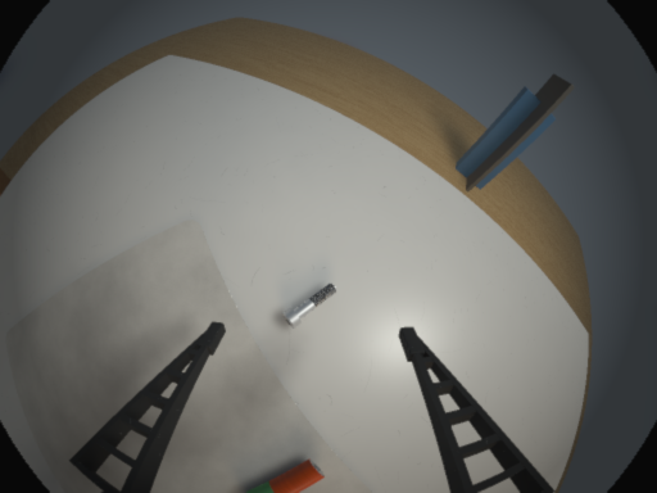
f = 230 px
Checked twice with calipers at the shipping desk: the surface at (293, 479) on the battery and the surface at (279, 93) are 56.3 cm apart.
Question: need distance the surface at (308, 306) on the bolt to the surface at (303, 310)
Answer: 0.6 cm

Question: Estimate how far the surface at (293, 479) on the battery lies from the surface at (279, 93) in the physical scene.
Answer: 56.3 cm

